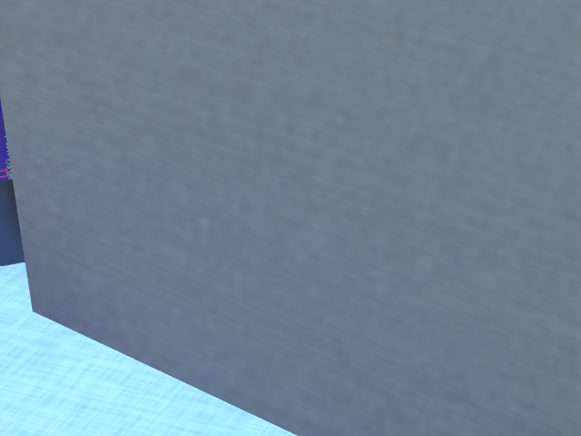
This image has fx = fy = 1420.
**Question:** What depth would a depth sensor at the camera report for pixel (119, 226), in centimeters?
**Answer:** 51.8 cm

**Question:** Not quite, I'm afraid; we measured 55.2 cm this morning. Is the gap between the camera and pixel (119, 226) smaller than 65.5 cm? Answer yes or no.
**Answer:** Yes

